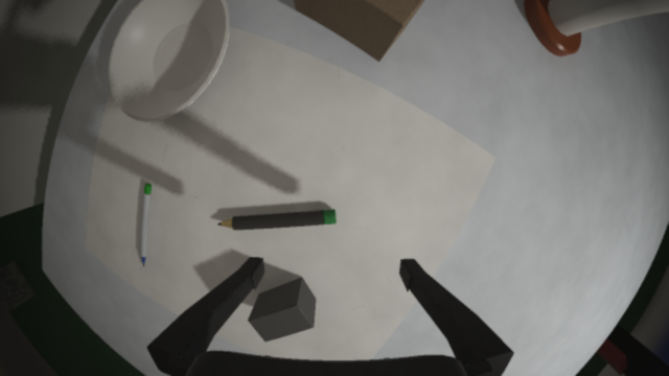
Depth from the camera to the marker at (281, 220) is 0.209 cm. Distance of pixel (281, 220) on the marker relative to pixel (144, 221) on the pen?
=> 0.152 meters
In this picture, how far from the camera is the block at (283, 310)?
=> 0.189 meters
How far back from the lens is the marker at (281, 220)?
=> That 0.209 cm doesn't fit this picture. I'd estimate 0.209 meters.
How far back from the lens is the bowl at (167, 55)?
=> 0.187 meters
